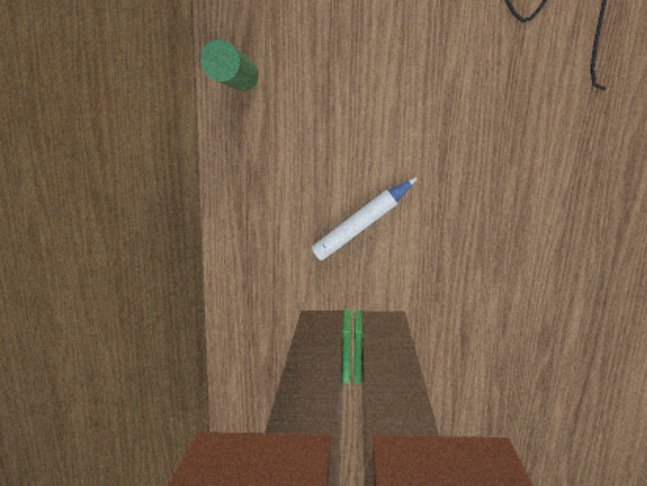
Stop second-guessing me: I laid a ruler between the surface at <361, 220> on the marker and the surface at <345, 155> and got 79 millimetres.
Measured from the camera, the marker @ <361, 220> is 450 millimetres away.
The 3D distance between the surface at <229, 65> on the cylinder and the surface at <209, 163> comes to 135 millimetres.
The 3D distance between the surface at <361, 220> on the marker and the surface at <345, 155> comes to 79 millimetres.
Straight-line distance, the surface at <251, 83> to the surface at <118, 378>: 1738 millimetres.
